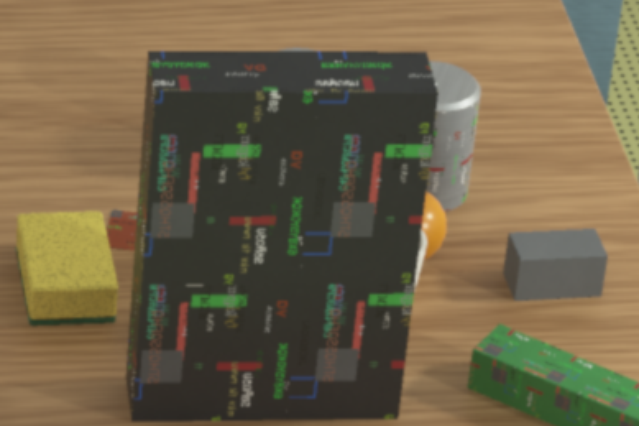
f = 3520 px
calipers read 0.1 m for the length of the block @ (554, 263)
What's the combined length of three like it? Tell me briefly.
Going by the figure you gave, it's 0.3 m.
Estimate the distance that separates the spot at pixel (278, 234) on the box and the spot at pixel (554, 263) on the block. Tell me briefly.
It comes to 0.4 m.
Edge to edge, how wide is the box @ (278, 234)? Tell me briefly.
0.26 m wide.
